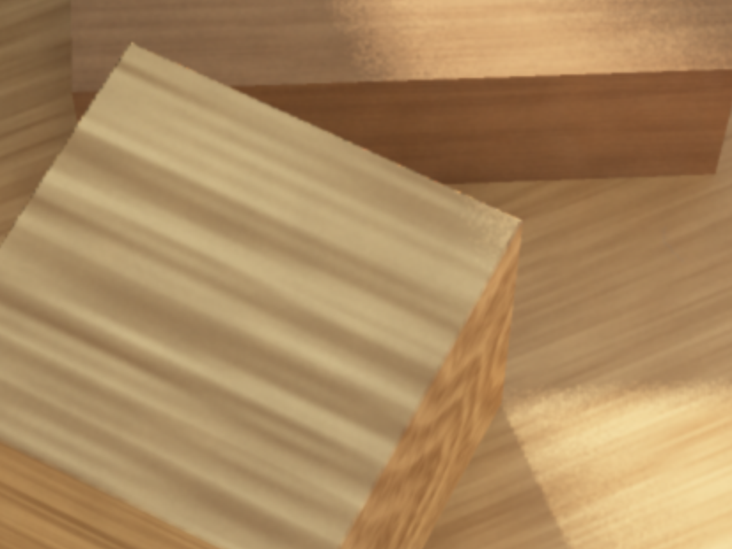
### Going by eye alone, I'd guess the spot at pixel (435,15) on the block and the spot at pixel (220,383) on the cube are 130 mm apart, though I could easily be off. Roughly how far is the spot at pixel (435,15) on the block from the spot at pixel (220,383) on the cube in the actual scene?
72 mm.

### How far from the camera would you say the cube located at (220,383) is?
309 mm.

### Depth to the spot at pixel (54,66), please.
388 mm.

